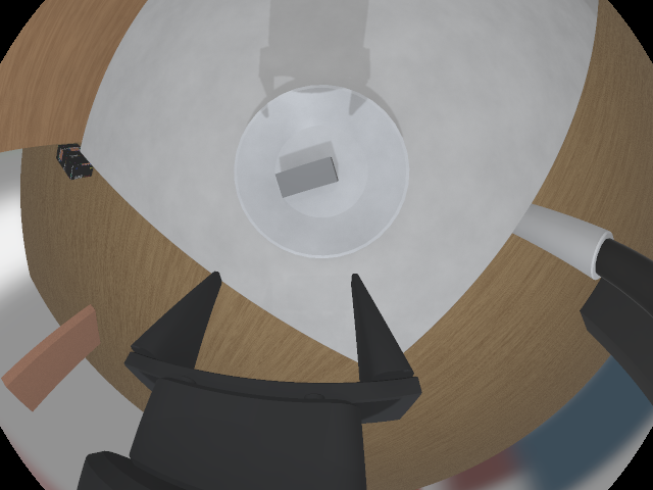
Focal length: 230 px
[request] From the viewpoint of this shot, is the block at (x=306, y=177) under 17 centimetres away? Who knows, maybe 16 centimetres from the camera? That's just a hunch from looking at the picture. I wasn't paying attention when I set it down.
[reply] No
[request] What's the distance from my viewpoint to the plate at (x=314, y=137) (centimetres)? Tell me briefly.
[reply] Approximately 21 centimetres.
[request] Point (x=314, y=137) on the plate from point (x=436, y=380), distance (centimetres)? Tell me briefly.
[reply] About 167 centimetres.
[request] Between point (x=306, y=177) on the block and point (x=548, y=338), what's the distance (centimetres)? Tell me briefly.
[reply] Straight line: 214 centimetres.
